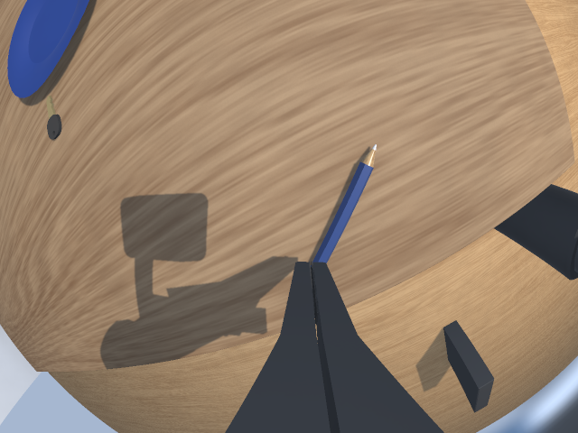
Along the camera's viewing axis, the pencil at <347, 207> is 12.8 centimeters out.
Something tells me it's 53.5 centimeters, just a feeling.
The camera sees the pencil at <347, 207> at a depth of 12.8 centimeters.
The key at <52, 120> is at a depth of 12.1 centimeters.
